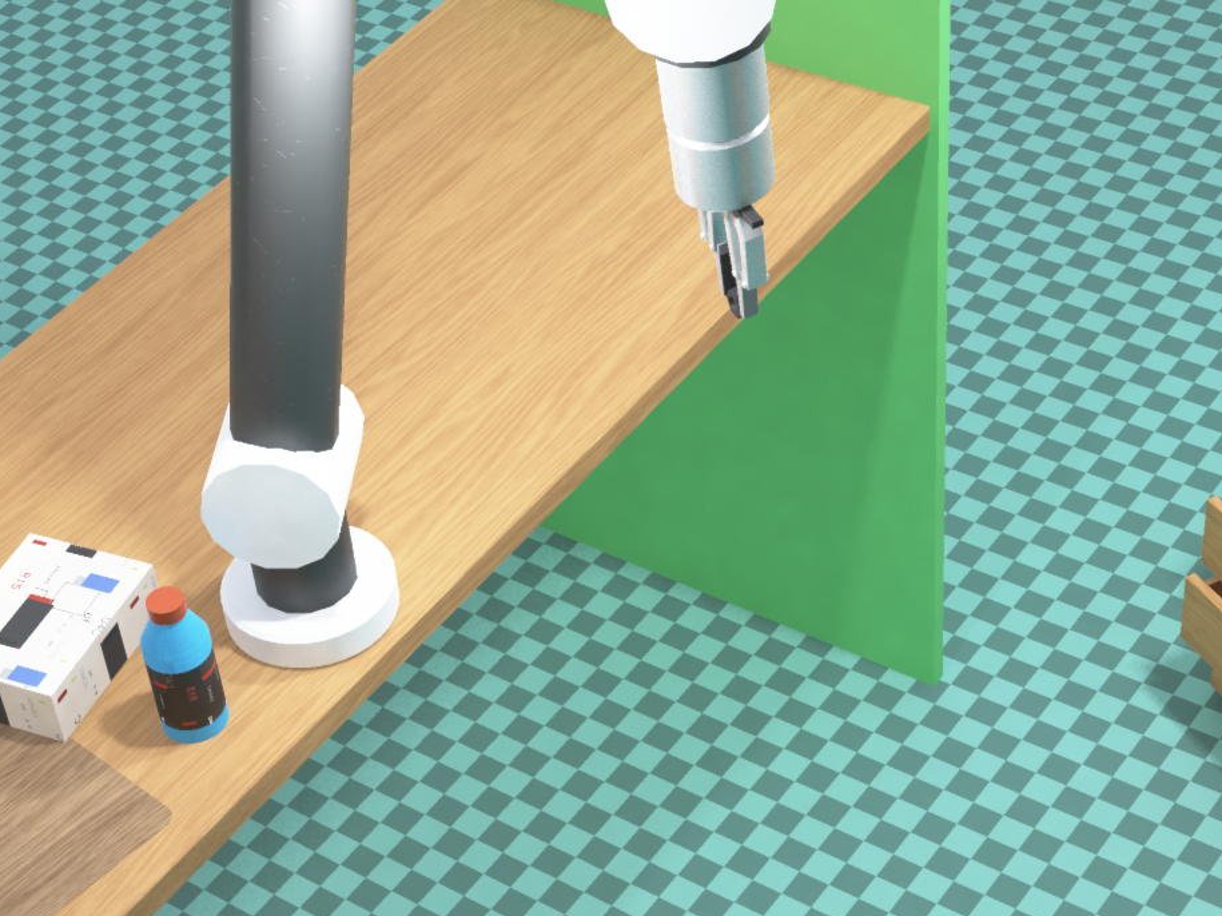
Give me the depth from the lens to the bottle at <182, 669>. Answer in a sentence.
The distance between the lens and the bottle at <182, 669> is 2.04 m.
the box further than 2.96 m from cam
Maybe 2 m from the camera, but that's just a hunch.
No.
